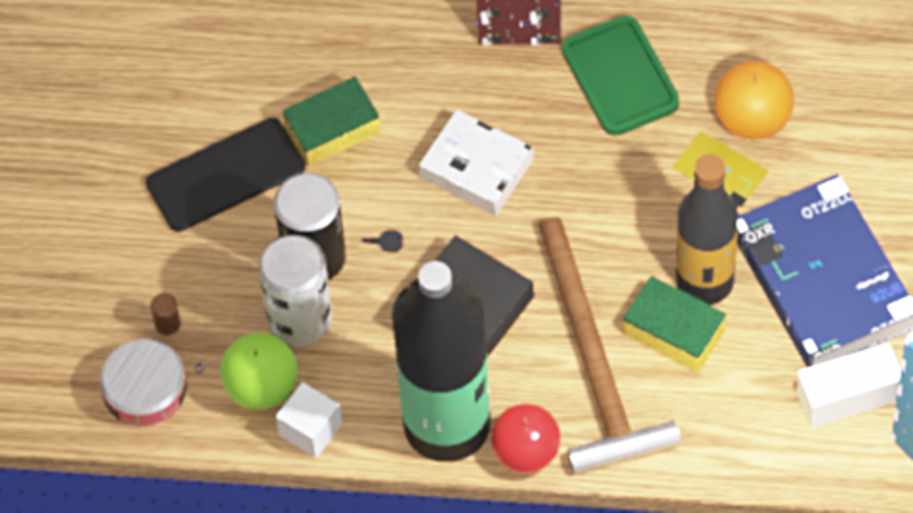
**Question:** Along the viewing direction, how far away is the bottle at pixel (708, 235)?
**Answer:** 3.84 m

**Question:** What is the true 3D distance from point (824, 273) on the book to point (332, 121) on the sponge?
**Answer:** 0.53 m

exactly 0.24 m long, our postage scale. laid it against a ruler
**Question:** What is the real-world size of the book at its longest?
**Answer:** 0.18 m

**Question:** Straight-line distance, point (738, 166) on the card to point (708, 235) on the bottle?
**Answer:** 0.22 m

